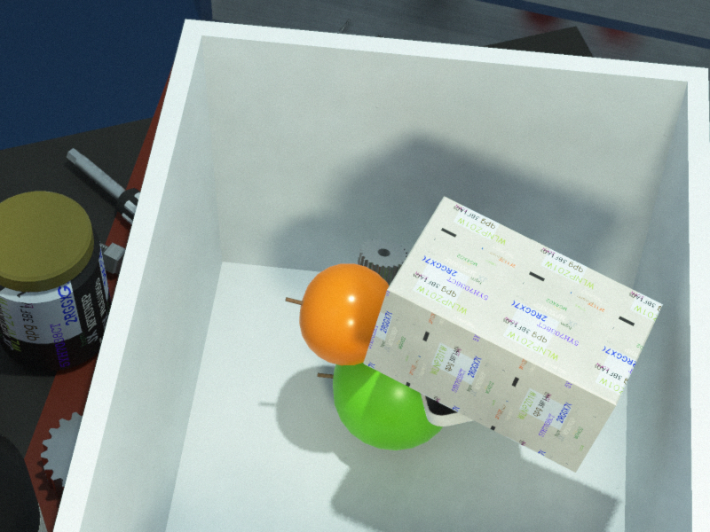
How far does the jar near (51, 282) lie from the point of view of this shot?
94.9 cm.

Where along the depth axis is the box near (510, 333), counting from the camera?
79.7 cm.

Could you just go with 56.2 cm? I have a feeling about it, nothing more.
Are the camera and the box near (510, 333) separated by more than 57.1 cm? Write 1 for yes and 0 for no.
1

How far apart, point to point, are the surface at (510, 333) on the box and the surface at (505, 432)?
7.3 cm.

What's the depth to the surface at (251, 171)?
99.5 cm.

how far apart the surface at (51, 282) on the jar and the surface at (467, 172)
26.2 cm.

